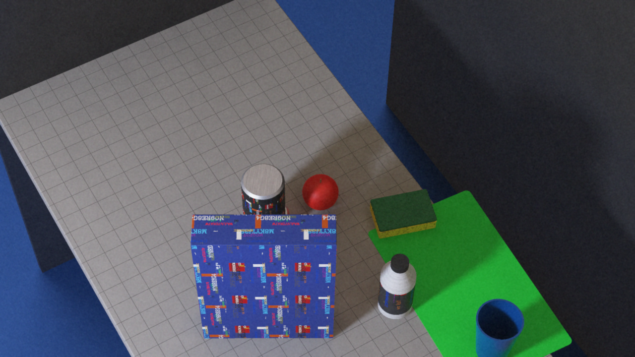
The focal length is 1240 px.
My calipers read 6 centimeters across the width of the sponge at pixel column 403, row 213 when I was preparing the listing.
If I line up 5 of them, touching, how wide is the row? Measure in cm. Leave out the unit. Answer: 30
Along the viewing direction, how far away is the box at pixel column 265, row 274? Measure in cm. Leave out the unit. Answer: 154
